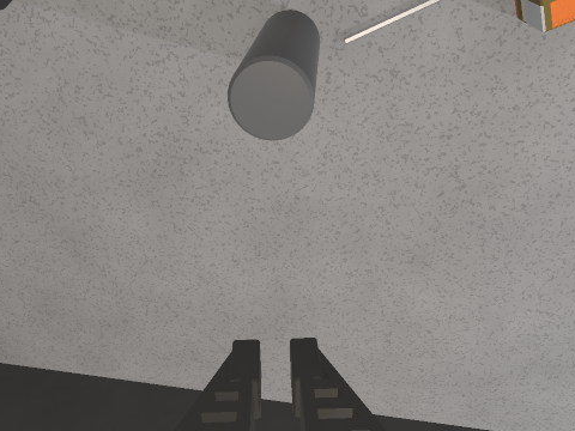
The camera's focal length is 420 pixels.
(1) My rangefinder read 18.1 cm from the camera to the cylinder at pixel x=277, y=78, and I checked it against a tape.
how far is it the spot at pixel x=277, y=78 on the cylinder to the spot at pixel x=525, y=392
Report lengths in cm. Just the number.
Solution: 46.7
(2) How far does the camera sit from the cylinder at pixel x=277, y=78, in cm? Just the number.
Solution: 18.1
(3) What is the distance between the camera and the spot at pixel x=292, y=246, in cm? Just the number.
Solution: 37.6
